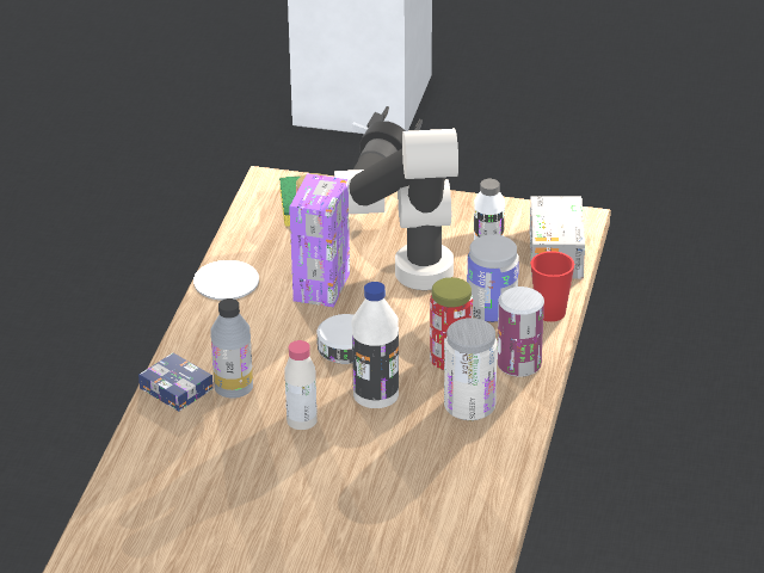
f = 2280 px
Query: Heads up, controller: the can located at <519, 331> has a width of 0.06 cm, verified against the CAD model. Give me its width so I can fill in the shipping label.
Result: It looks closer to 0.06 m, so I'd double-check that 0.06 cm.
